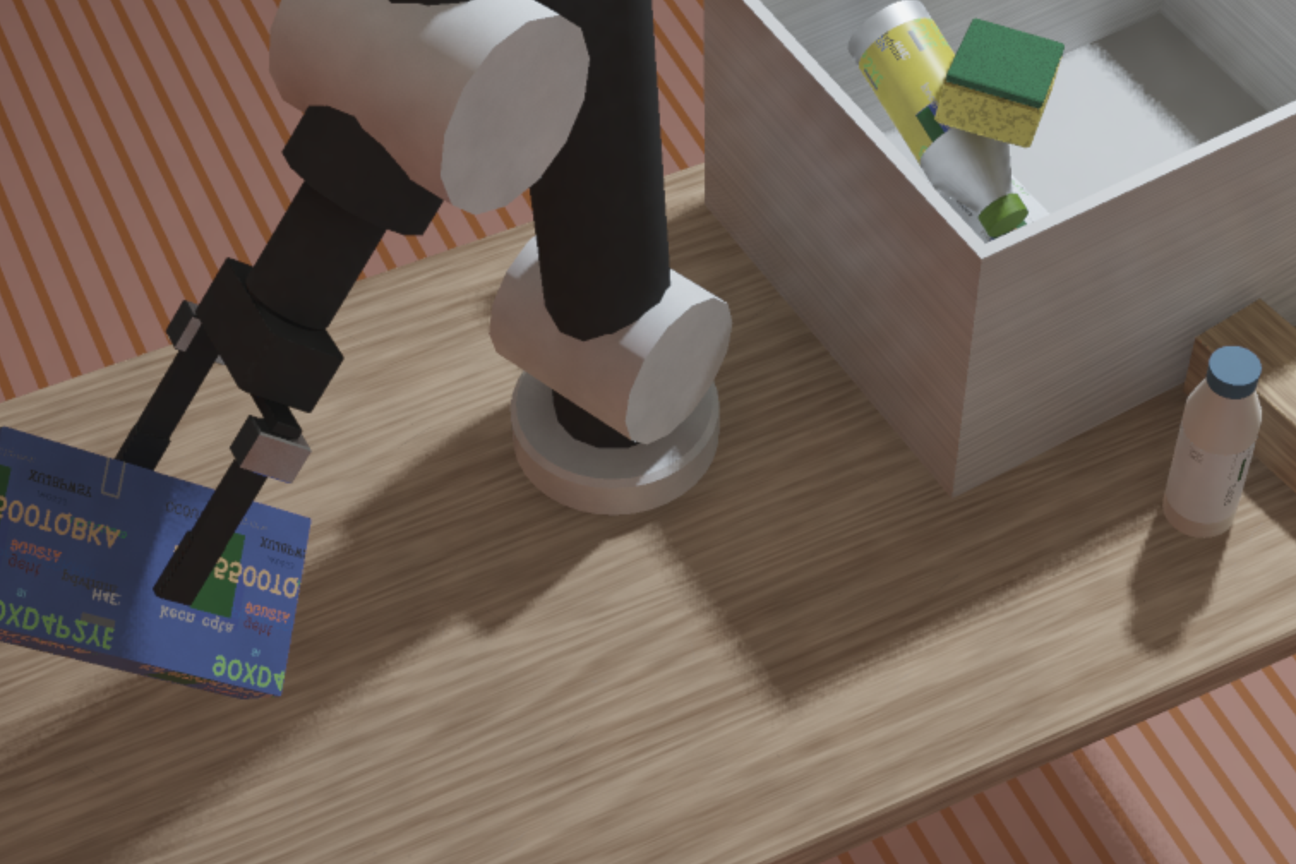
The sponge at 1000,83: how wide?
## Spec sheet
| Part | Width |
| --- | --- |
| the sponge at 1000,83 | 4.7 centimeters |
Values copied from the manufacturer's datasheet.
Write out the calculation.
Physical size = 4.7 cm, as given
No estimate is needed, so the answer is 4.7 cm.
